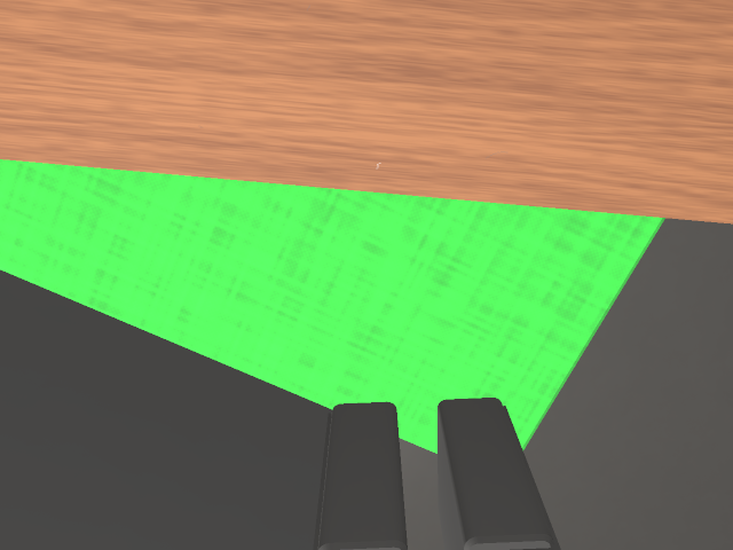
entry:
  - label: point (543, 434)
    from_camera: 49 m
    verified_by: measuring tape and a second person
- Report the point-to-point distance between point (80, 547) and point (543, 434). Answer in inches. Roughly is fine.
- ~40 in
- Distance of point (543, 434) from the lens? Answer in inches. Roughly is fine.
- 49 m can't be right. It looks like about 49 in.
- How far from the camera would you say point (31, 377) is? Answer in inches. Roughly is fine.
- ~20 in
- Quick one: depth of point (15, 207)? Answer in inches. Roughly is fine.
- ~9 in
